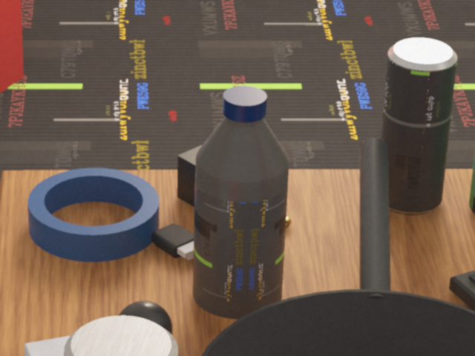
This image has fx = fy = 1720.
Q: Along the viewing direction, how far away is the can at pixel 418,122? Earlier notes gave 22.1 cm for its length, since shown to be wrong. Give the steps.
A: True span ≈ 14.0 cm
Opposite edges: (409, 215), (423, 39)
Span in pixels = √((423 - 409)² + (215 - 39)²) = 177 px
Distance = focal length · true span / span in pixels = 1720 · 14.0 / 177 = 136.0 cm
